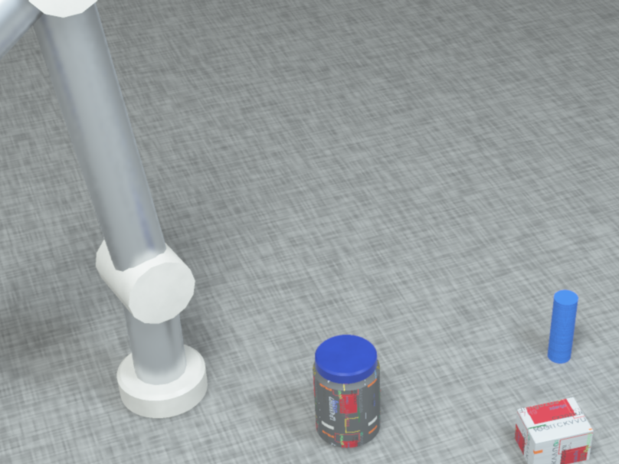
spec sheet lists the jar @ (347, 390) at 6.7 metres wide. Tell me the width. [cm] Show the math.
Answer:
6.7 metres can't be right, so I'll go by the picture.
Depth ≈ 127.1 cm
Endpoints: (314, 391), (379, 390)
Size in the image = √((379 − 314)² + (391 − 390)²) = 65 px
Focal length ≈ 1200 px
Physical size = depth × size in the image / focal length = 127.1 × 65 / 1200 = 6.9 cm
